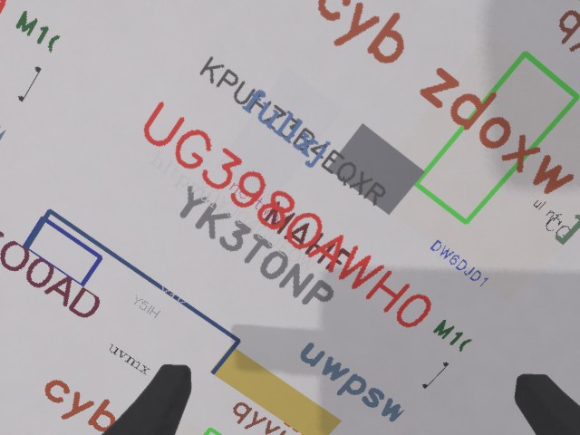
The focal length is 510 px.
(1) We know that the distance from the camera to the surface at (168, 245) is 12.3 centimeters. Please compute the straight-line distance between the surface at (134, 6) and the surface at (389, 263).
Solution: 8.1 centimeters
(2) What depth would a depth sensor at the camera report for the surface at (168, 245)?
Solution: 12.3 centimeters
